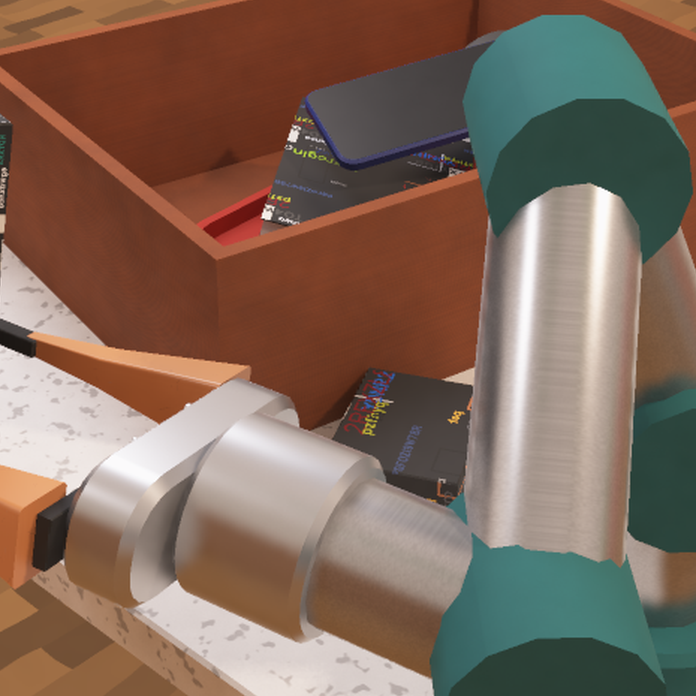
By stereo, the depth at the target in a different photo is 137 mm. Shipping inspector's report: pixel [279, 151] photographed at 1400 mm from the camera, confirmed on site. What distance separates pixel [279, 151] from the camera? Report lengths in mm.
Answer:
1400 mm.
